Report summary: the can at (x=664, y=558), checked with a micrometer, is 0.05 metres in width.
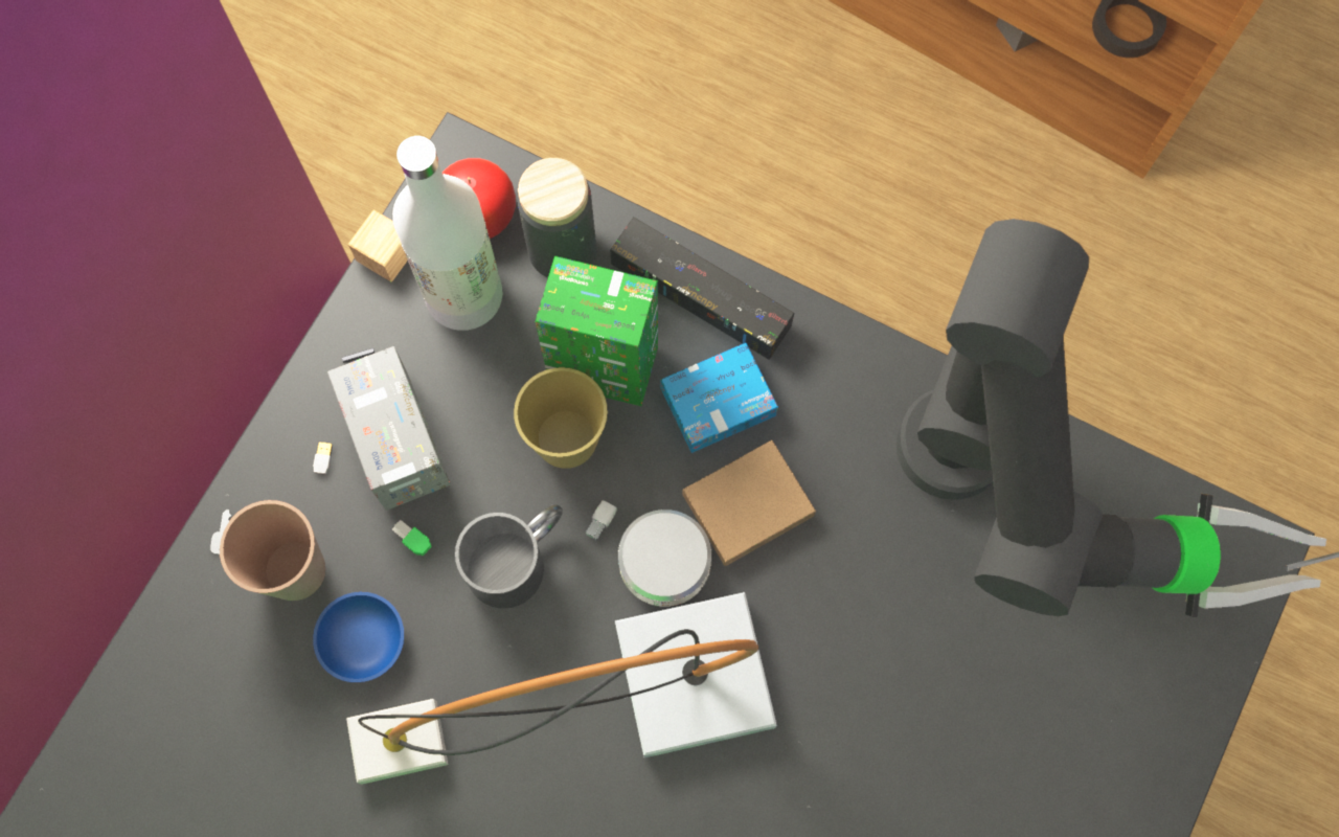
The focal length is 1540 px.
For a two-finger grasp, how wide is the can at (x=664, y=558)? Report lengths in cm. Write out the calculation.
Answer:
Physical span ~ 5.0 cm (your figure)
So the width is 5.0 cm.
